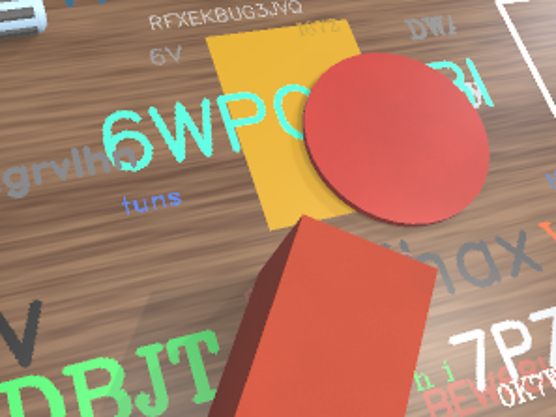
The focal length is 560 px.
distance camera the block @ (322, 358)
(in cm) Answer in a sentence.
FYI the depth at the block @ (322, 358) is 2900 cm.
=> 2900 cm can't be right. It looks like about 17.3 cm.
